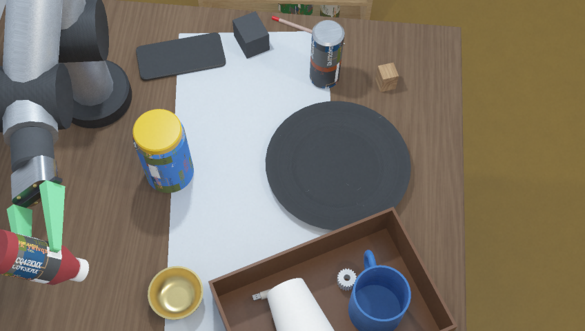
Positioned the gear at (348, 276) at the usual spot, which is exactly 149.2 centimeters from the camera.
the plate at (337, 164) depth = 162.4 centimeters.
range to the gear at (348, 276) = 149.2 centimeters.
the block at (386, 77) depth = 167.5 centimeters.
